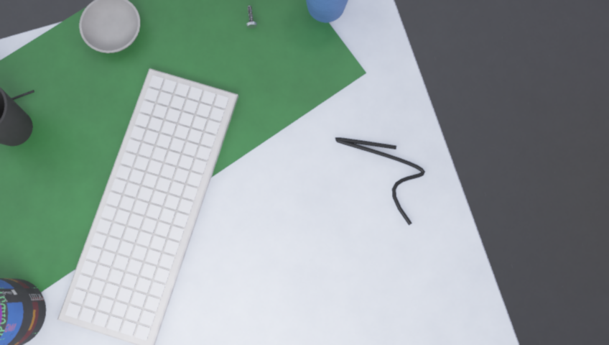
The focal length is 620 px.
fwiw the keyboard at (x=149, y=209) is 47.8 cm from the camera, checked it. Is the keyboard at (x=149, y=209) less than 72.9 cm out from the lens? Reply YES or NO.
YES.
